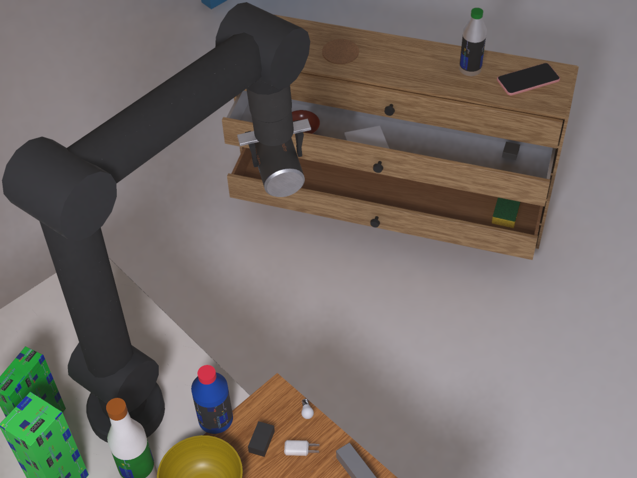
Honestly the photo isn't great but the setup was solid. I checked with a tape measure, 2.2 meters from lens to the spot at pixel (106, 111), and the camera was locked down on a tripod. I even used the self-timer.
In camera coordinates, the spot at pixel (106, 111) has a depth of 2.2 meters.
